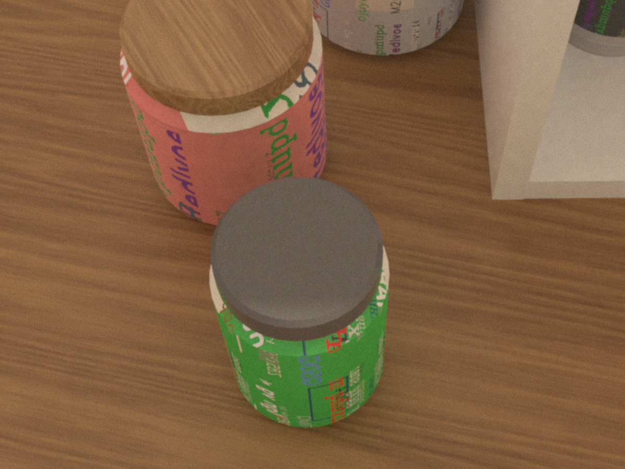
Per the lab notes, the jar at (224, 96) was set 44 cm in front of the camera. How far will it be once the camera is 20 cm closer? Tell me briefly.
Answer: Going by the figure you gave, it's 24 cm.
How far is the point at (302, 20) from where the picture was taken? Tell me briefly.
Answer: That's 45.8 cm.
